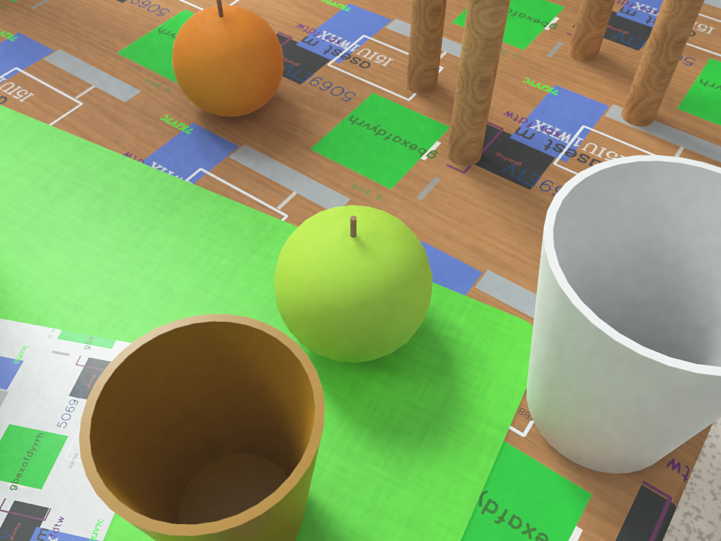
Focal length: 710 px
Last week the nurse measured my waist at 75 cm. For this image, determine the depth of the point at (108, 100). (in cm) 43.2 cm
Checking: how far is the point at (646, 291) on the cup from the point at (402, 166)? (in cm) 15.6 cm
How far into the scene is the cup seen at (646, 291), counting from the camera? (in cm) 29.5 cm
